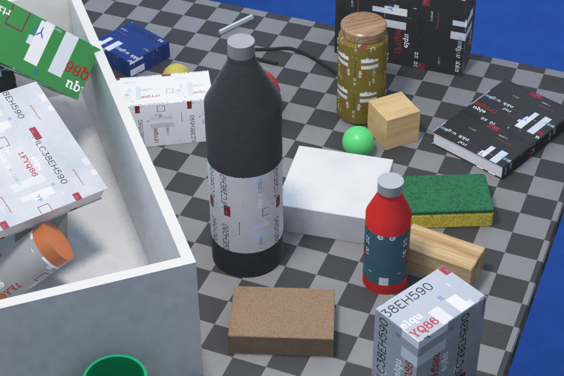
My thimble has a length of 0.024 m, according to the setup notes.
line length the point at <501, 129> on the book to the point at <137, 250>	0.53 m
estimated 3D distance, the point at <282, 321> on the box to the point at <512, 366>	1.24 m
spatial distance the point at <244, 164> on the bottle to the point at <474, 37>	2.22 m
